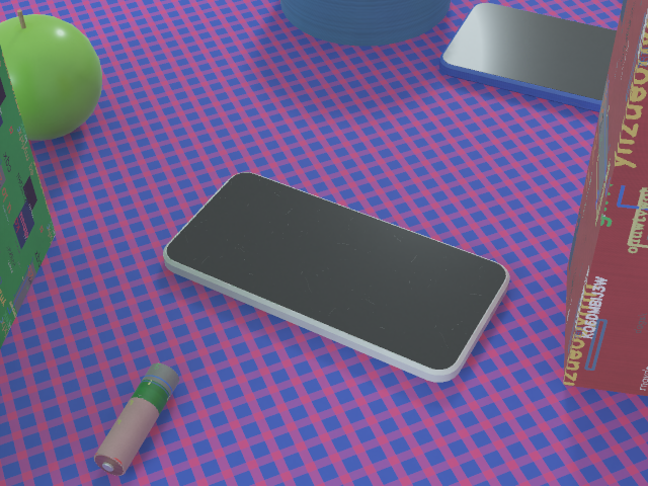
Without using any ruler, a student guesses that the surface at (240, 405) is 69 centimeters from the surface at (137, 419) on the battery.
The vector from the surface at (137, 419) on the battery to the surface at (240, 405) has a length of 4.6 centimeters.
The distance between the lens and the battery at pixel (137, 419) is 42.4 centimeters.
